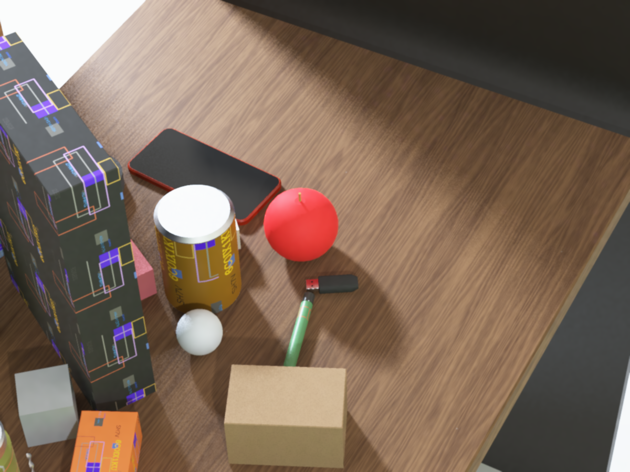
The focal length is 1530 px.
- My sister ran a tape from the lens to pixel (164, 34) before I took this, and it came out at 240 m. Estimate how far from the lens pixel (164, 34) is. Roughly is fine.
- 240 m can't be right. It looks like about 1.7 m.
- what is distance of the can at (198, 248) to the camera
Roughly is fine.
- 1.4 m
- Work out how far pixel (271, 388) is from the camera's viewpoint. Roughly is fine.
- 1.3 m
